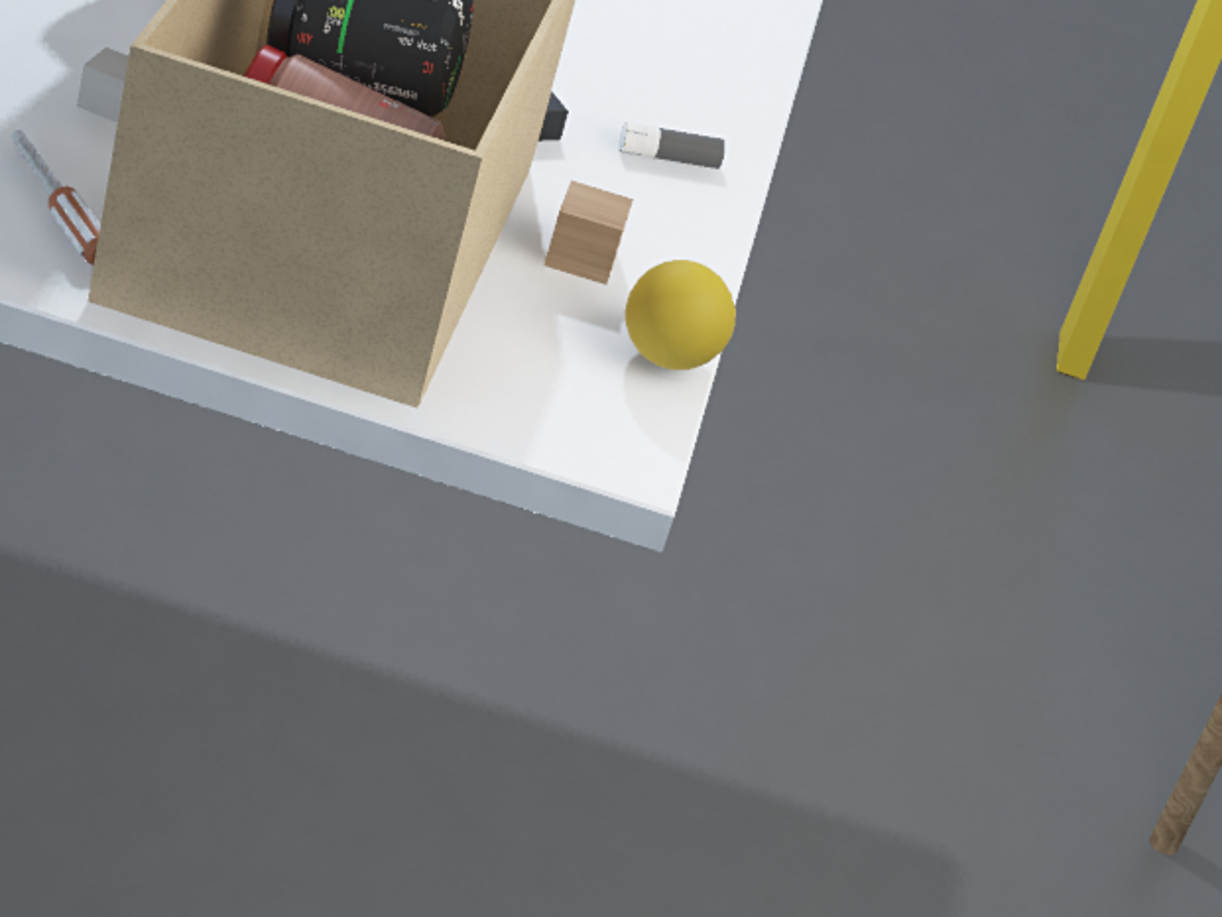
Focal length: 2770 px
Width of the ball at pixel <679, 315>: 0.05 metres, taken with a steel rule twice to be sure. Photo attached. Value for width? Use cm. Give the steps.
Real size = 5.0 cm (as stated)
Answer: 5.0 cm
